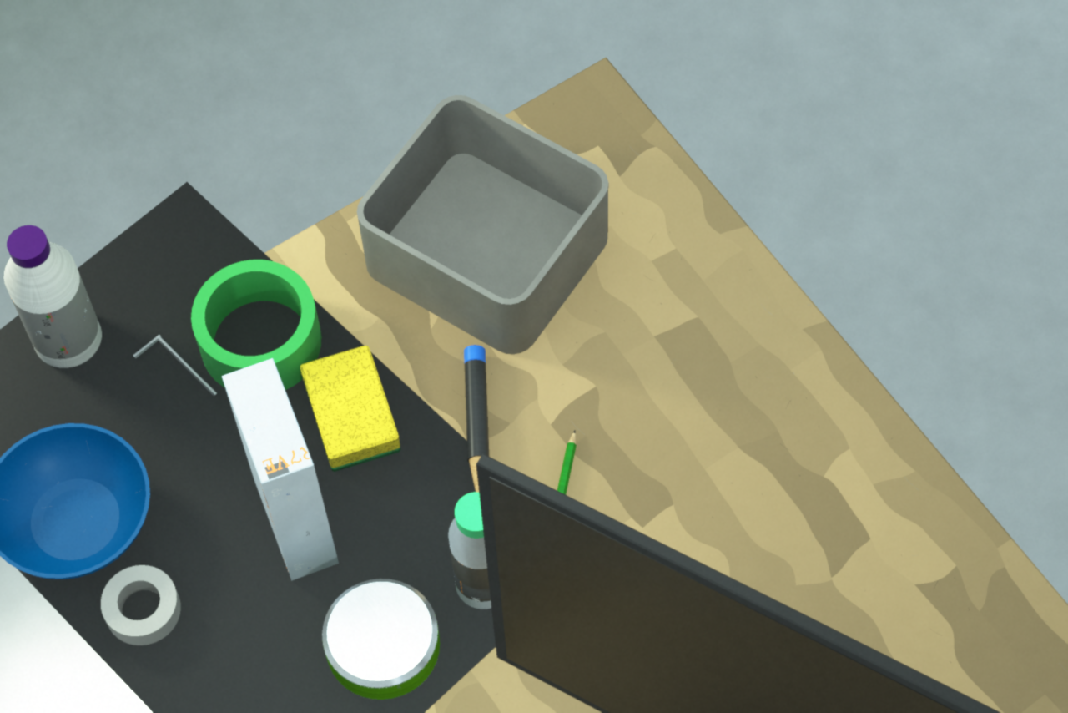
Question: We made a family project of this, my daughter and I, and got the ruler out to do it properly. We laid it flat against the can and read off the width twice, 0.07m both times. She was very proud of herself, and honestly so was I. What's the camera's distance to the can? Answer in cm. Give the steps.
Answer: True size = 7.0 cm (given)
Edges: (325, 654), (436, 624)
Apparent size = √((436 − 325)² + (654 − 624)²) = 115 px
Focal length ≈ 2290 px
Distance = focal length × true size ÷ apparent size = 2290 × 7.0 ÷ 115 = 139.4 cm
